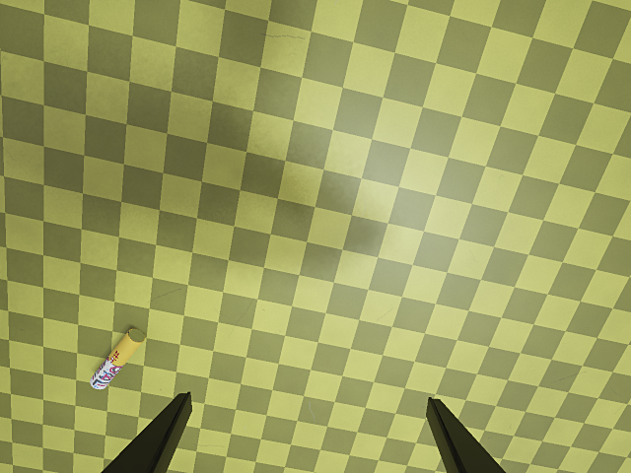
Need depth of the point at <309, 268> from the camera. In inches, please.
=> roughly 8.1 inches
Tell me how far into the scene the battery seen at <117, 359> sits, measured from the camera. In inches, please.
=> roughly 8.4 inches
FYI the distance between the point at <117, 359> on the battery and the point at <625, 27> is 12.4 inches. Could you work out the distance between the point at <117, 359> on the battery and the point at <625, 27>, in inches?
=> 12.4 inches
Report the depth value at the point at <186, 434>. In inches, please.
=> roughly 9.6 inches
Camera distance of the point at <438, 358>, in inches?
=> roughly 8.9 inches
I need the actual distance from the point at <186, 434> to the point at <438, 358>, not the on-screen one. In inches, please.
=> roughly 6.8 inches
